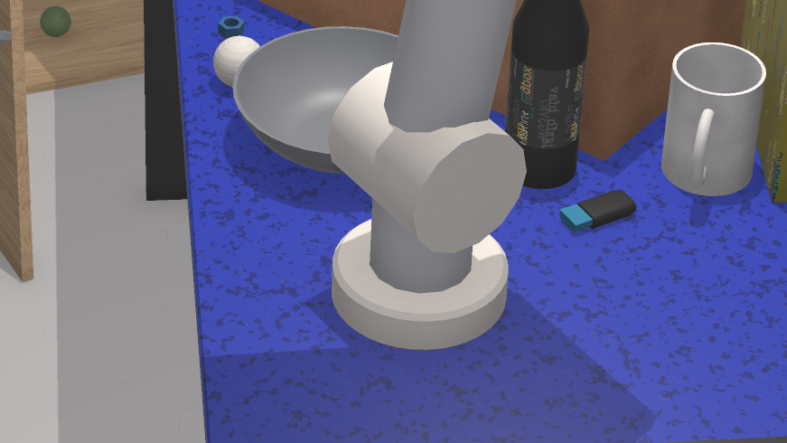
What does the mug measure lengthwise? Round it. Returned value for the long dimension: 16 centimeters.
16 centimeters
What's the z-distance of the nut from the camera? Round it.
314 centimeters
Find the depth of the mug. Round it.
289 centimeters
